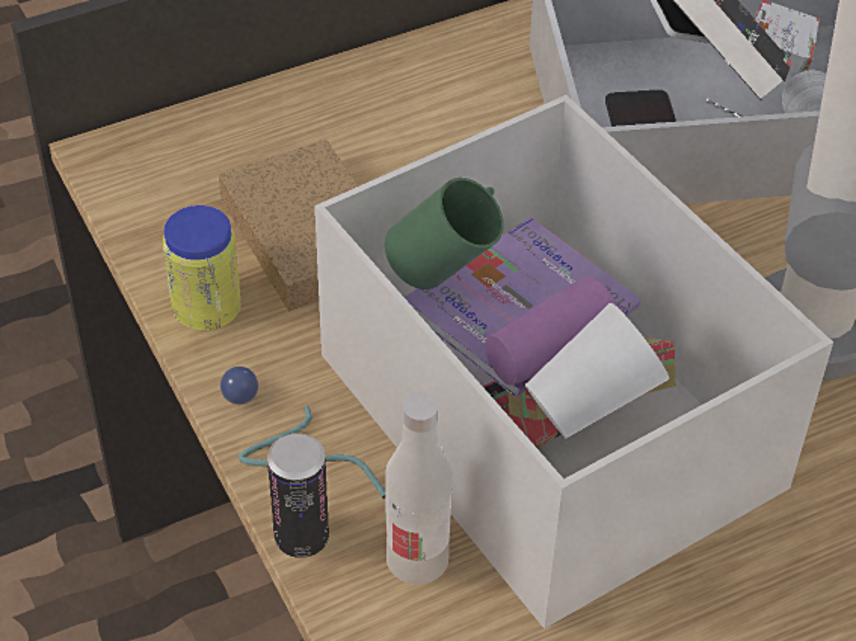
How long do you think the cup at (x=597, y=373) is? 0.4 ft
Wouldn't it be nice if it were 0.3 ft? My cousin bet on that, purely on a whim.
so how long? 0.4 ft
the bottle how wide 0.2 ft
